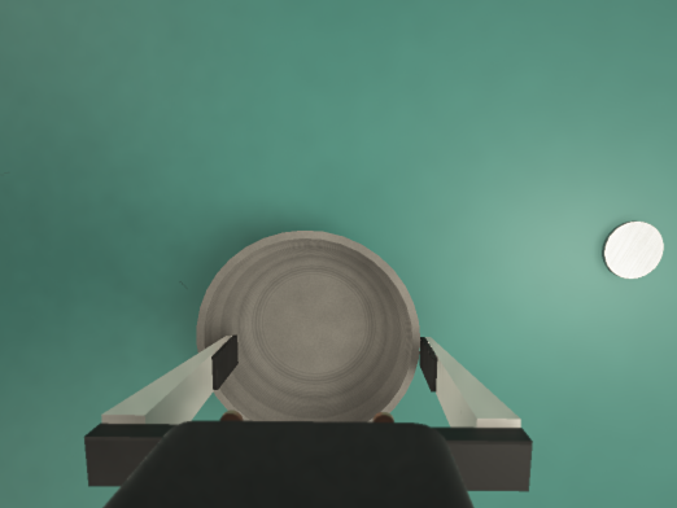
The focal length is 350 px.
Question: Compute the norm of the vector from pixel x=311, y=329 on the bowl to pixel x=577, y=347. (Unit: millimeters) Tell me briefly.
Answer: Around 124 mm.

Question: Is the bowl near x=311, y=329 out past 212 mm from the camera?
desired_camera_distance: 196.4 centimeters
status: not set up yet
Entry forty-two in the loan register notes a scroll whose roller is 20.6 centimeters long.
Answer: No

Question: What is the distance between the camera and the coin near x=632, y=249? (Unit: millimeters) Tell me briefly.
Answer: Maybe 149 mm.

